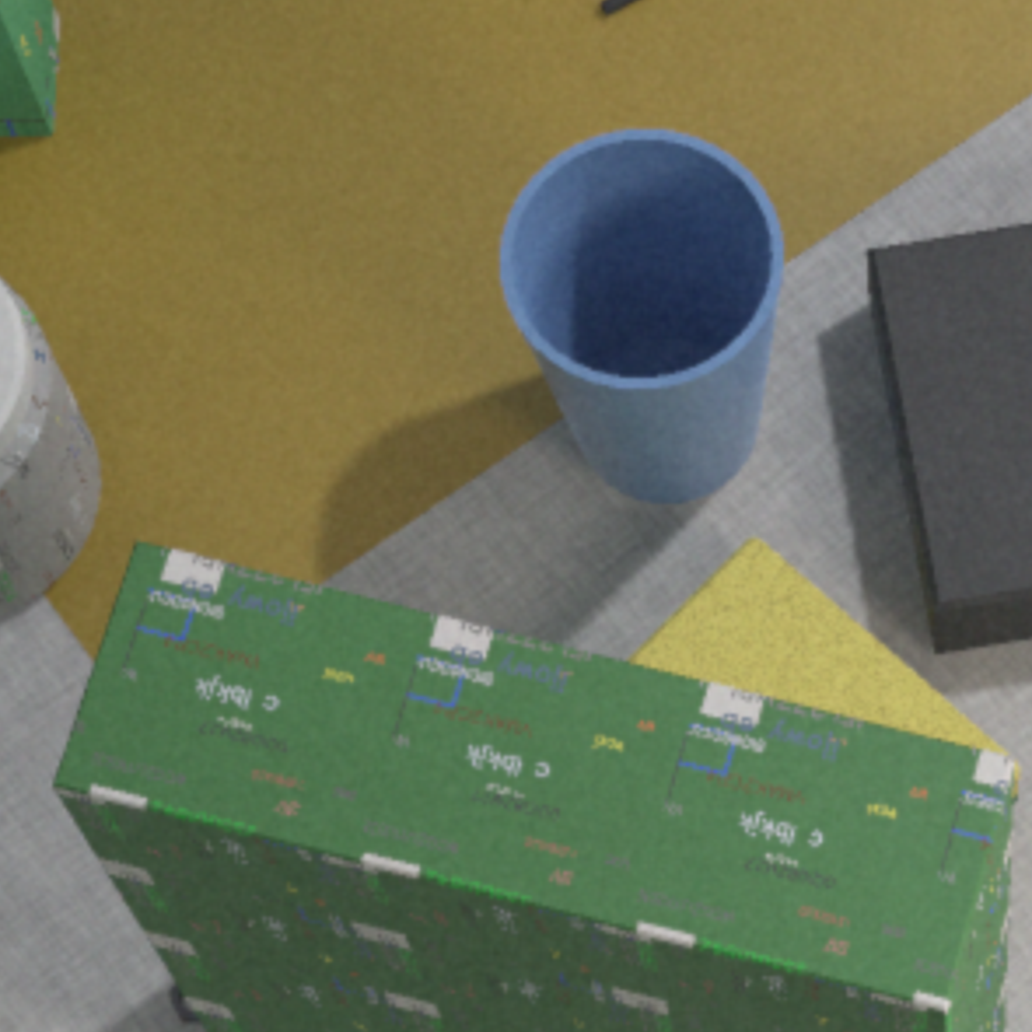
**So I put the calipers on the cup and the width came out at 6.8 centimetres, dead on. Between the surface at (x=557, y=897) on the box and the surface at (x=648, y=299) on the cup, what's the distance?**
~31.5 centimetres

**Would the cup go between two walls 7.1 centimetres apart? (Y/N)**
Y

